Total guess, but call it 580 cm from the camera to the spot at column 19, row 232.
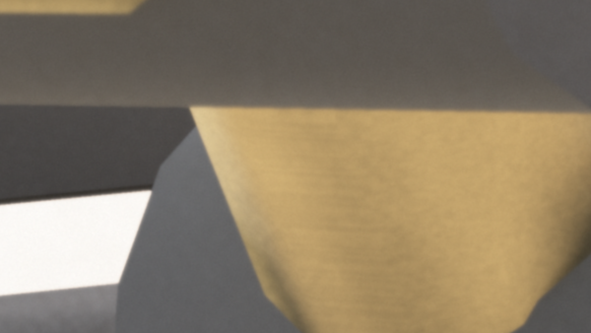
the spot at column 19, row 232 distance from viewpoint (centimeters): 395
